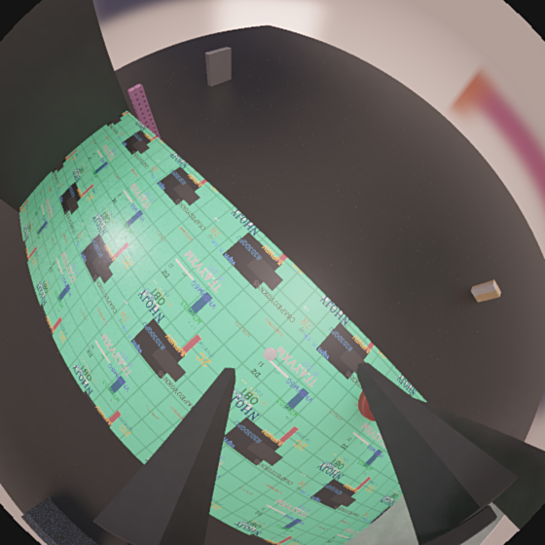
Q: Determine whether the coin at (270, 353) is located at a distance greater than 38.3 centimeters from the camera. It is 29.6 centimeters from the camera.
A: no
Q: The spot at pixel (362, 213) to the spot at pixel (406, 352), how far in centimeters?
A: It comes to 80.1 centimeters.
